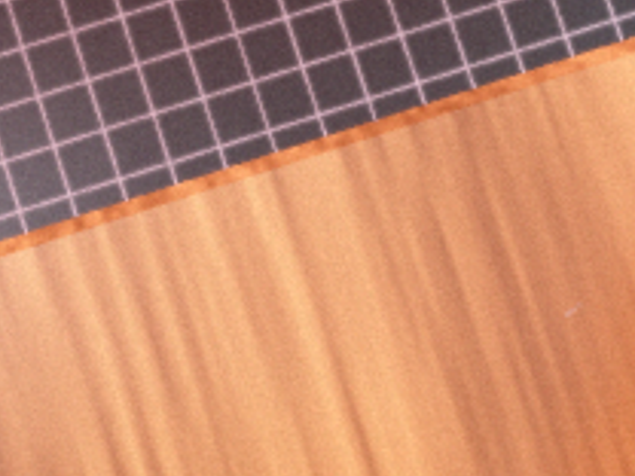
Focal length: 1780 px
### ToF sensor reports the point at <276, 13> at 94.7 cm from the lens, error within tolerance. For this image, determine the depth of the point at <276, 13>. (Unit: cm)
94.7 cm

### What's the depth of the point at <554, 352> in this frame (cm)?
18.1 cm

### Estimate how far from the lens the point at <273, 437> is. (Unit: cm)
17.8 cm

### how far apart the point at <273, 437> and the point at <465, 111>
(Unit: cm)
3.8 cm

